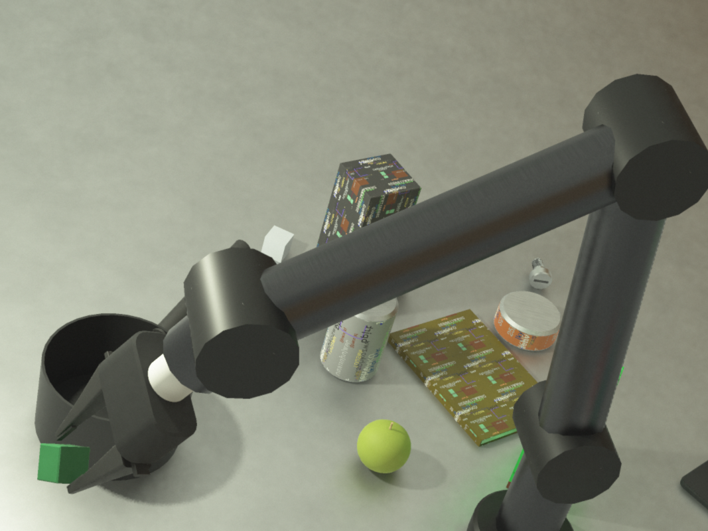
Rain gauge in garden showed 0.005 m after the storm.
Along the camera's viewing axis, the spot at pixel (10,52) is 2.34 m out.
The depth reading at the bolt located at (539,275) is 2.18 m.
